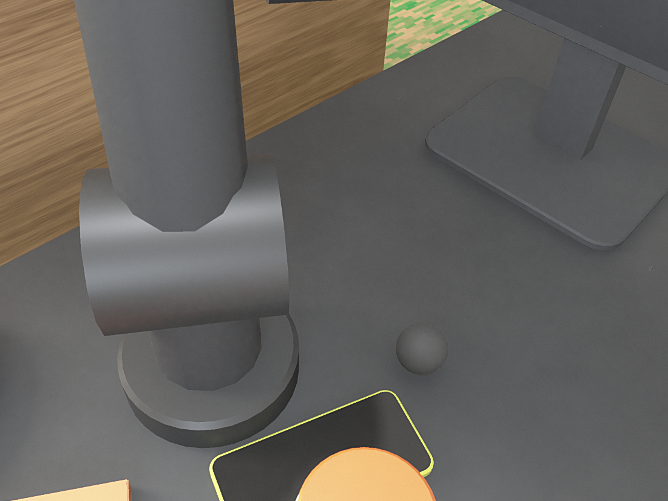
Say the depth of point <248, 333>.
0.475 metres from the camera.
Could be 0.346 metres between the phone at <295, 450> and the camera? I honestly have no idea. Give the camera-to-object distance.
It's roughly 0.497 metres from the lens.
